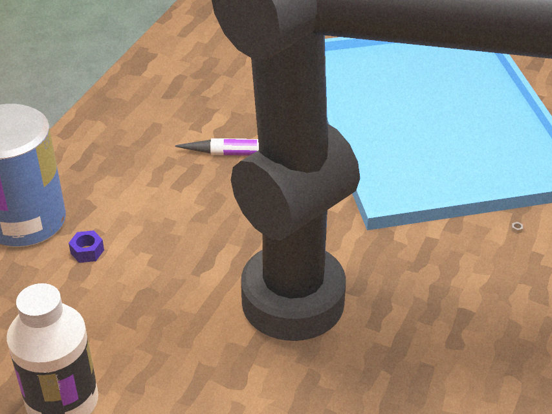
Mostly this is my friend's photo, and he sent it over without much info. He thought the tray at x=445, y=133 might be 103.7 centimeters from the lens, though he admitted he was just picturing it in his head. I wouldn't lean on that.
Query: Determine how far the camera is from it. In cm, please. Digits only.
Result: 100.3
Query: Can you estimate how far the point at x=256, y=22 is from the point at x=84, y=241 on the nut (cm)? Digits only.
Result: 33.8
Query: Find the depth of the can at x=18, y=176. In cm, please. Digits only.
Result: 82.7
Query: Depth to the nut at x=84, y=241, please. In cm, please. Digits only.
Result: 88.2
